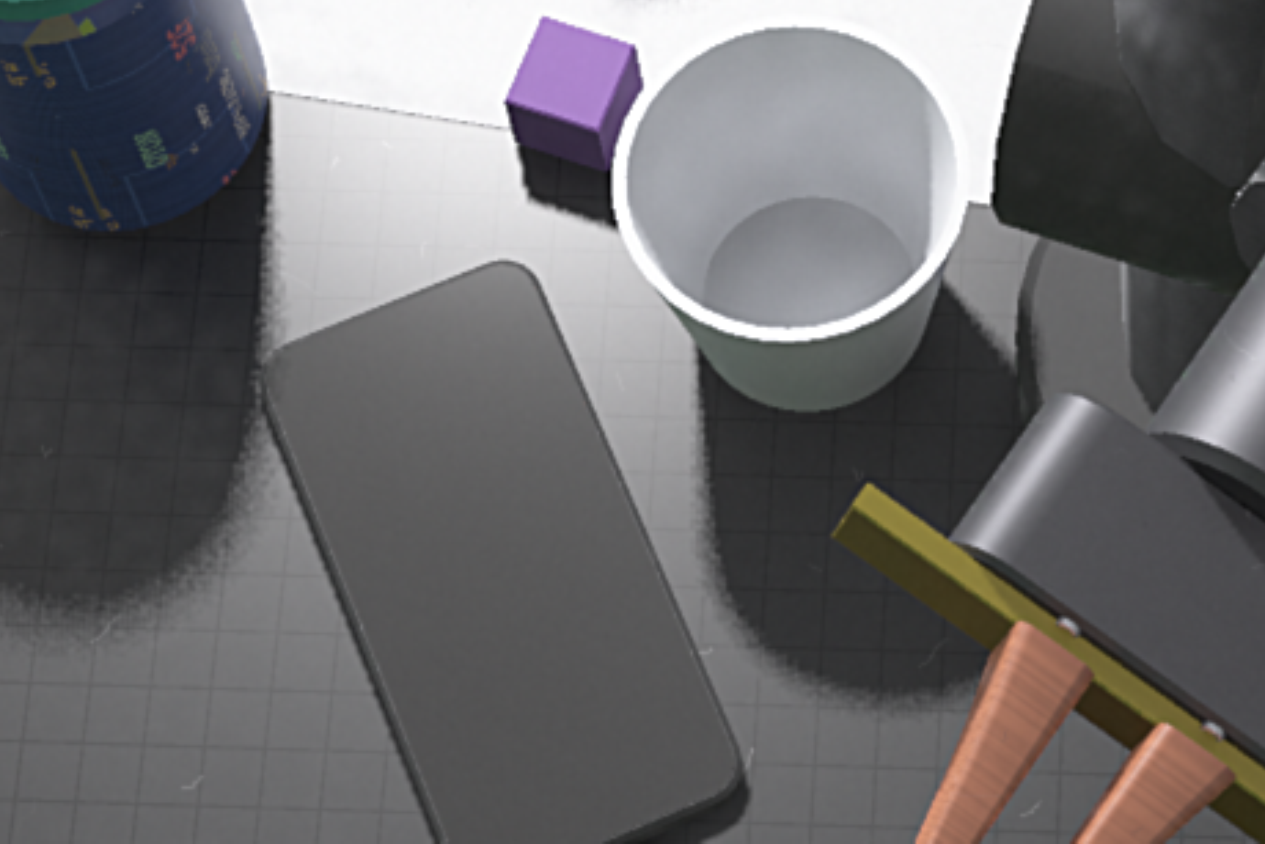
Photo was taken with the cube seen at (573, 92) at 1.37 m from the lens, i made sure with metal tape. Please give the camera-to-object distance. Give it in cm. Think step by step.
Depth = 137.0 cm, as given
So the depth is 137.0 cm.
